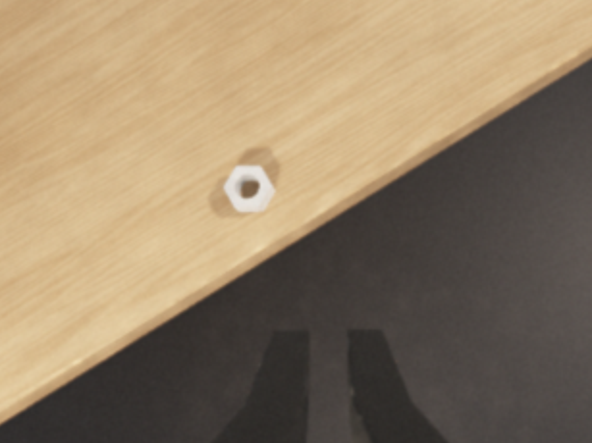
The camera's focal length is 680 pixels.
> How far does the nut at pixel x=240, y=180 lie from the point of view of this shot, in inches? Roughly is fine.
17 inches from the camera.
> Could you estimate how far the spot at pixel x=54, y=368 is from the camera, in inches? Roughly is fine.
I'd estimate 17 inches.
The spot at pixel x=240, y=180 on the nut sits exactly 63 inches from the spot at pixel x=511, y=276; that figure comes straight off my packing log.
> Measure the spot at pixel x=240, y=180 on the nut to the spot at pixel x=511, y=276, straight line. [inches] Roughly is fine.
It comes to 63 inches.
